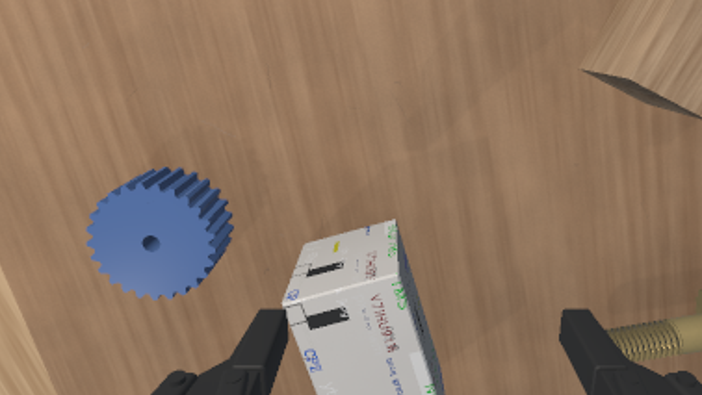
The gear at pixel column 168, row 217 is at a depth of 200 mm.
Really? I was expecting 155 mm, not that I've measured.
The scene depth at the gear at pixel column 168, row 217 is 200 mm.
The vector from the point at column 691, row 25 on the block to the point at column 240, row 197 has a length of 192 mm.
